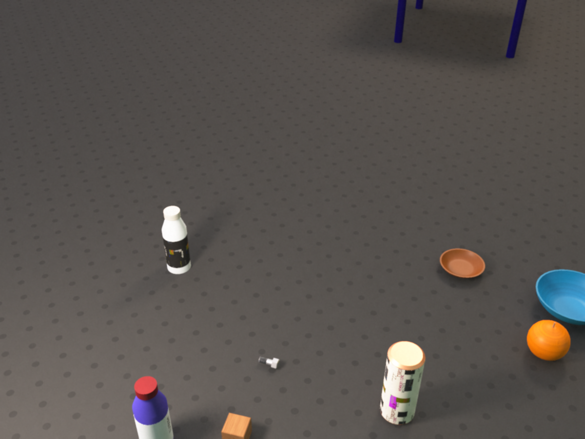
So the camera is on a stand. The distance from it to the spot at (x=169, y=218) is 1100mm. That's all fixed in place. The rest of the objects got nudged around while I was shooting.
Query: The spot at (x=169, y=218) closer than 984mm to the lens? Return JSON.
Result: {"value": false}
